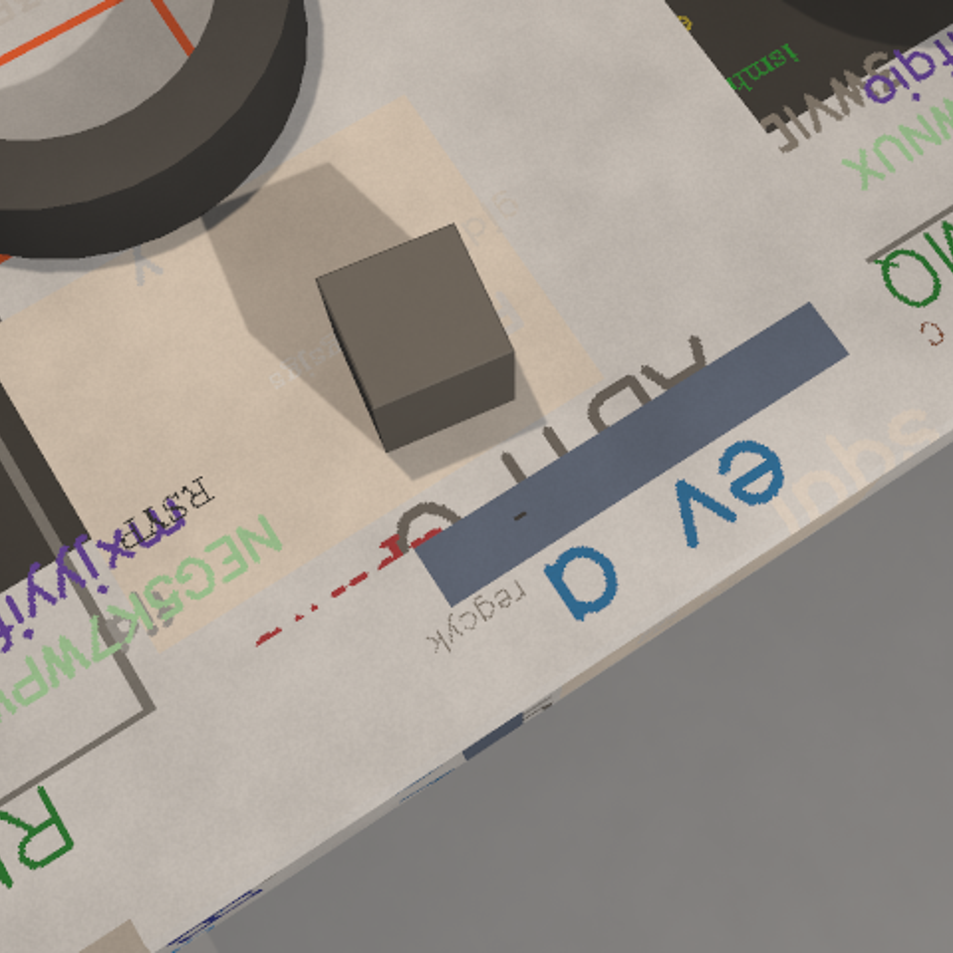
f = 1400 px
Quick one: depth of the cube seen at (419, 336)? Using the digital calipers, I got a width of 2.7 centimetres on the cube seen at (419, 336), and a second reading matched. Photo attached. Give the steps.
Real size: about 2.7 cm (your figure)
Endpoints: (348, 367), (492, 306)
Apparent size = sqrt((492 - 348)^2 + (367 - 306)^2) = 156 px
Depth = focal length * real size / apparent size = 1400 * 2.7 / 156 = 24.2 cm
